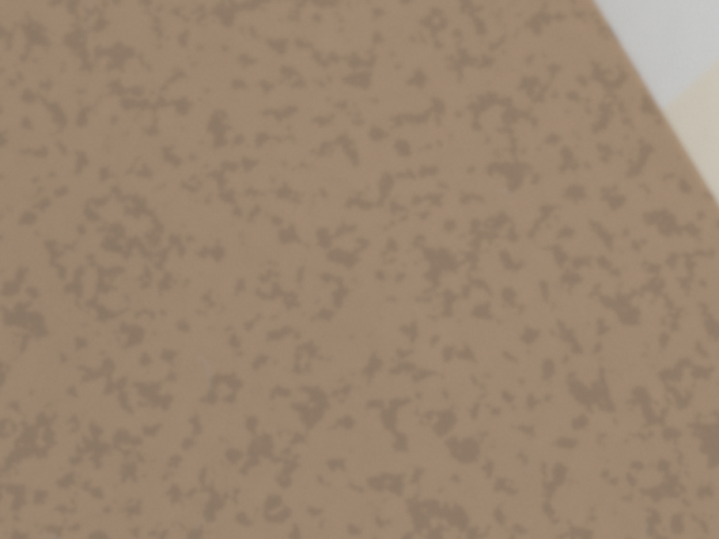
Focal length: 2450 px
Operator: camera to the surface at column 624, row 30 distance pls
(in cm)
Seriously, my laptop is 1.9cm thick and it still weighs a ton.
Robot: 26.3
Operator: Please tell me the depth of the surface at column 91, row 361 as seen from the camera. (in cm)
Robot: 18.3
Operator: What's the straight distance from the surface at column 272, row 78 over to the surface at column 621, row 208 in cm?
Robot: 2.9
